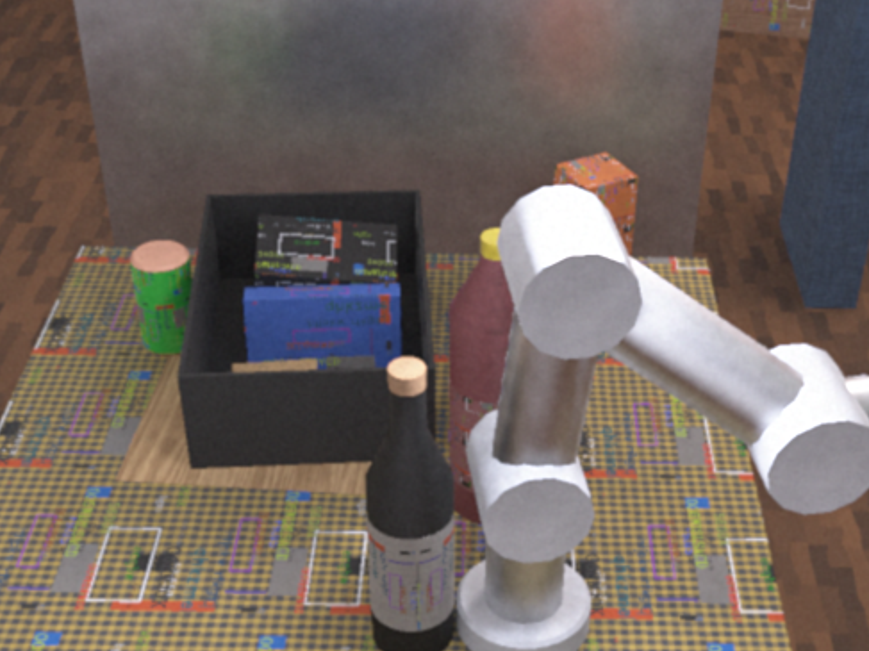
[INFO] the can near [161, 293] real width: 58 mm
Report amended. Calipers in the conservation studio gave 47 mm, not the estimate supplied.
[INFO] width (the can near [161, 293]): 47 mm
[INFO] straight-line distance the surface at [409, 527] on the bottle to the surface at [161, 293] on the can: 460 mm
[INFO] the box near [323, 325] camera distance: 1294 mm
